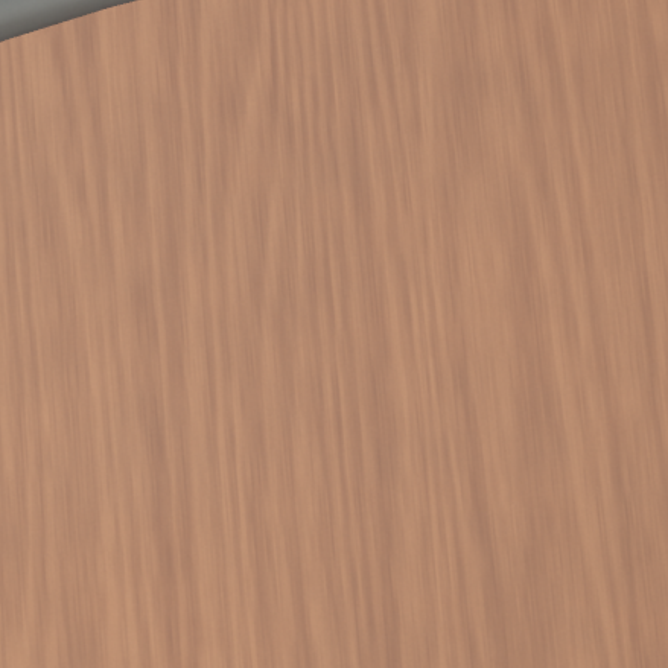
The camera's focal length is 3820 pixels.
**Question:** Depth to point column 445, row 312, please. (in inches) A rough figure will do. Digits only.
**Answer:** 36

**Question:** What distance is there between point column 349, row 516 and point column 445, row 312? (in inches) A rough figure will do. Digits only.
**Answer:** 2

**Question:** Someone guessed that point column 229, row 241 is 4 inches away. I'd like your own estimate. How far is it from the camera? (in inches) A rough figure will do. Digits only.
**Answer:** 36

